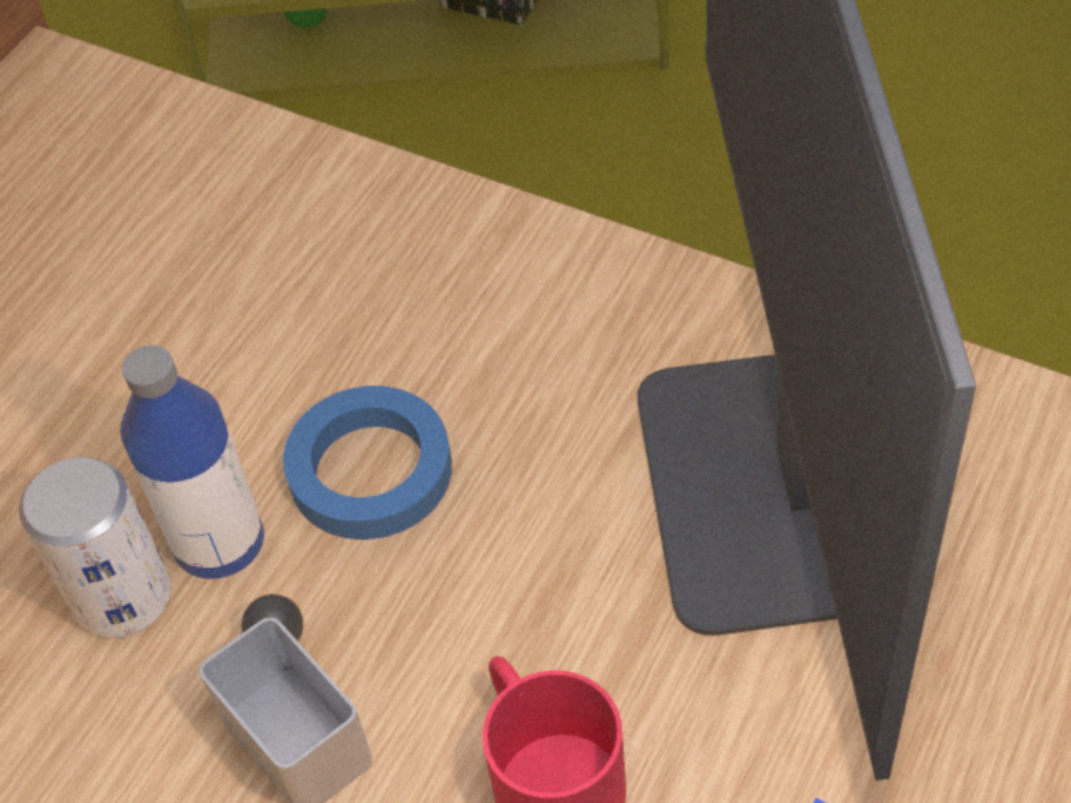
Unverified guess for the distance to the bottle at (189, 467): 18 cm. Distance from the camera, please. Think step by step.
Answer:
Physical size ≈ 6.1 cm
Endpoints: (139, 481), (231, 440)
Size in pixels = √((231 − 139)² + (481 − 440)²) = 101 px
Focal length ≈ 1770 px
Distance from the camera = focal length × physical size / size in pixels = 1770 × 6.1 / 101 = 106.9 cm
